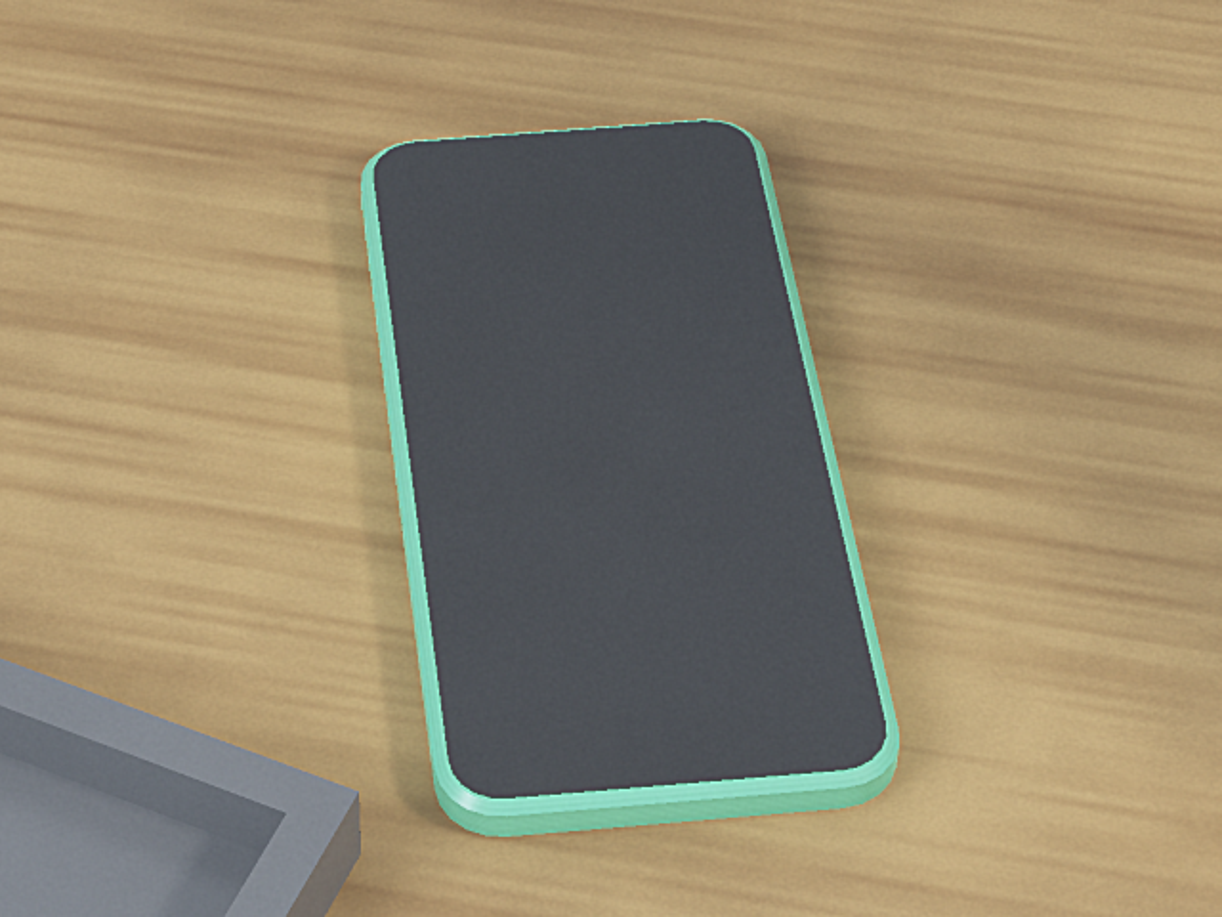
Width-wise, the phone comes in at 0.07 m.
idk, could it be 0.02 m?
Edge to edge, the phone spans 0.07 m.
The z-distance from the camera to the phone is 0.58 m.
